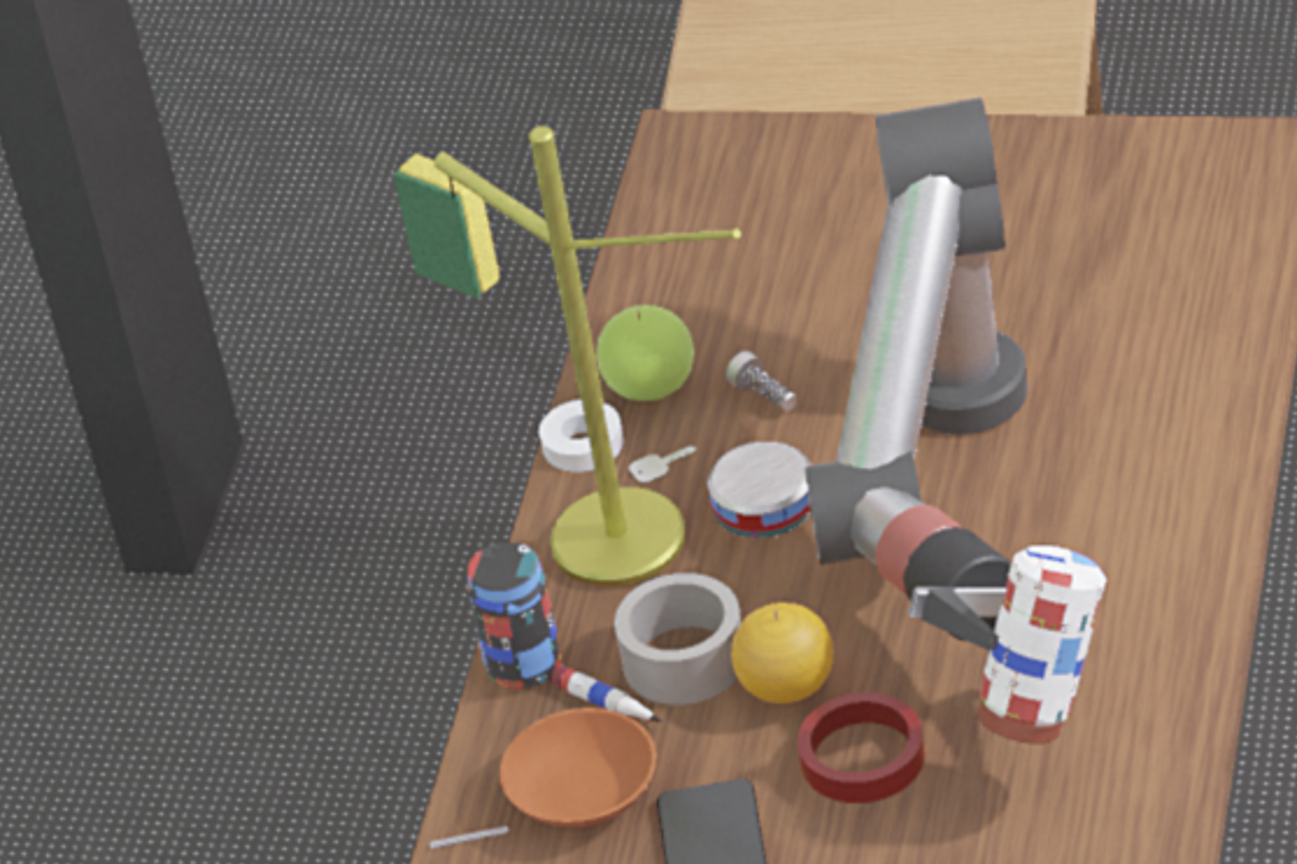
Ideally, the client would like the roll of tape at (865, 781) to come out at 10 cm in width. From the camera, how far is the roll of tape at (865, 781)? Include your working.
True span: about 9.4 cm
Endpoints: (799, 747), (923, 747)
Span in the image = 923 - 799 = 124 px
Focal length: about 4810 px
Distance from the camera = focal length * true span / span in the image = 4810 * 9.4 / 124 = 364.6 cm
